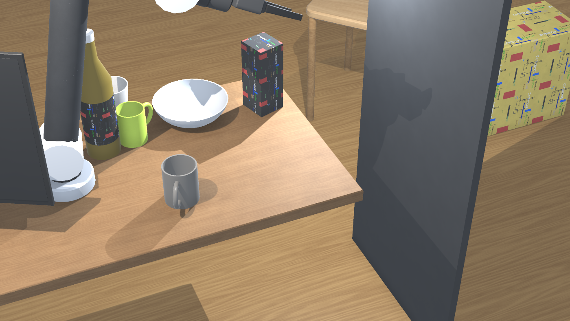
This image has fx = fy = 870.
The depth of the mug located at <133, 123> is 6.3 feet.
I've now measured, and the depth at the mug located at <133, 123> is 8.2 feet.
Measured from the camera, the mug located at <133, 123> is 8.2 feet away.
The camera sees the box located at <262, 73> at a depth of 8.5 feet.
